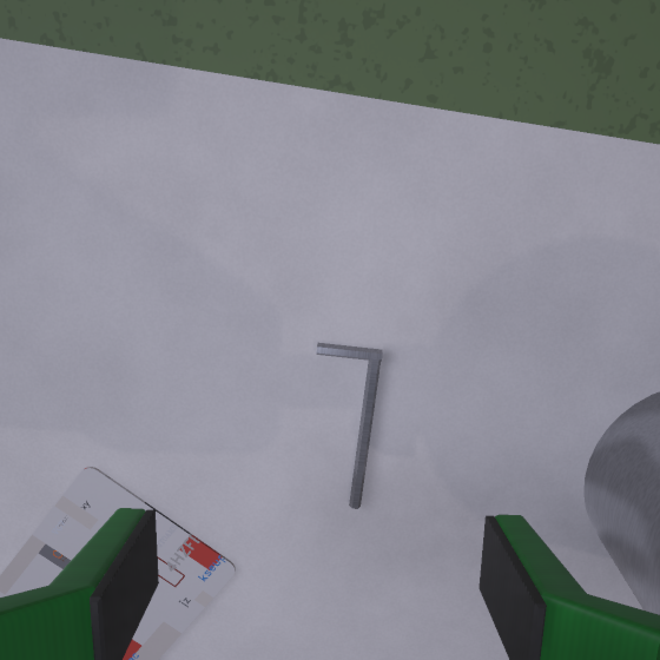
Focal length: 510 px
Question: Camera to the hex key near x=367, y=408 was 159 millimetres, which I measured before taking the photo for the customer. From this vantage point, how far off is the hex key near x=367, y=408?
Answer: 159 millimetres.

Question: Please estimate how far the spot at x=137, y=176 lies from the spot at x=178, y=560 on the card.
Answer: 126 millimetres.

